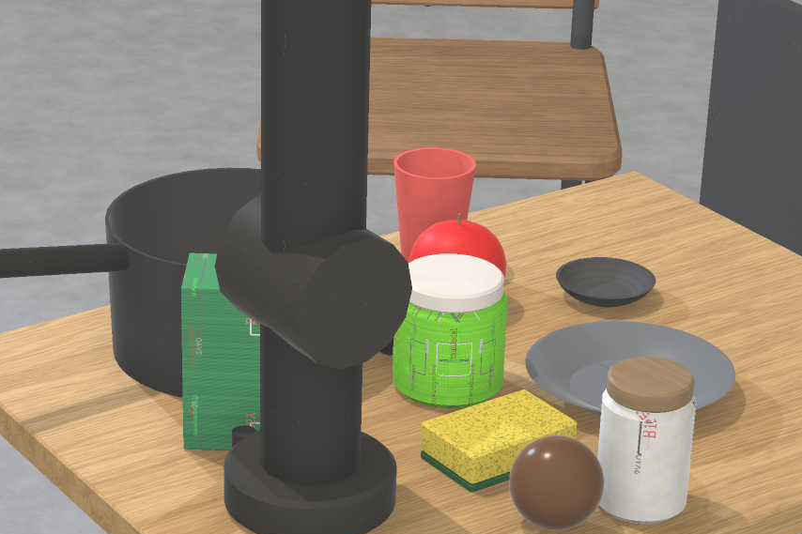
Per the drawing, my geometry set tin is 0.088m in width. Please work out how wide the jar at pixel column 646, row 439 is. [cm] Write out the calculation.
Distance ~ 166.2 cm
Edge pixels: (599, 436), (691, 444)
Apparent size = sqrt((691 - 599)**2 + (444 - 436)**2) = 92 px
Focal length ~ 2370 px
True size = distance * apparent size / focal length = 166.2 * 92 / 2370 = 6.5 cm
